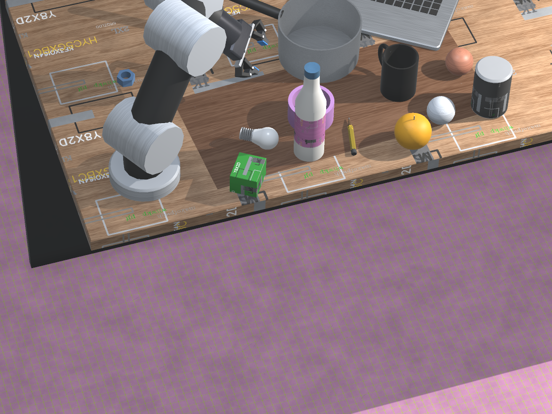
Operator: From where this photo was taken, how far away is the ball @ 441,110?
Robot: About 407cm
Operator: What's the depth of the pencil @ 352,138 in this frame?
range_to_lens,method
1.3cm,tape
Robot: Roughly 407cm. The 1.3cm figure must have the wrong number or unit.
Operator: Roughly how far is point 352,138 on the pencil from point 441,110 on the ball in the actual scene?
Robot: About 18cm
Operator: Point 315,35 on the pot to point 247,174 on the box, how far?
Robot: About 45cm
